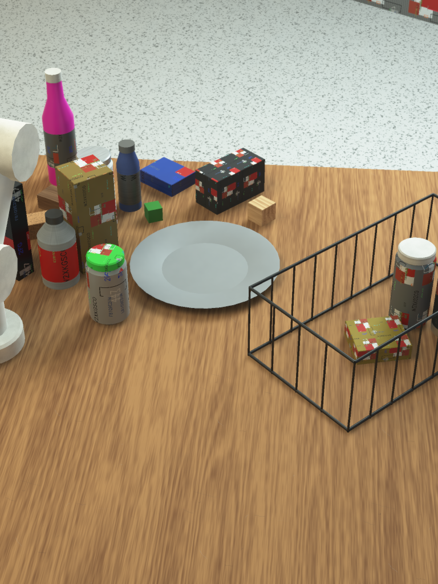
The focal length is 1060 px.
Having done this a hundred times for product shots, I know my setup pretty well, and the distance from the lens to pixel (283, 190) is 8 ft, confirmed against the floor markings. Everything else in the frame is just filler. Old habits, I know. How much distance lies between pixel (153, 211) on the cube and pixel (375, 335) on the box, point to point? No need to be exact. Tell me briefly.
2 ft
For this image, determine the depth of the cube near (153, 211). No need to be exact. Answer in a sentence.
The camera is 8 ft from the cube near (153, 211).
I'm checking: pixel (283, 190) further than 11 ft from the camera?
No.
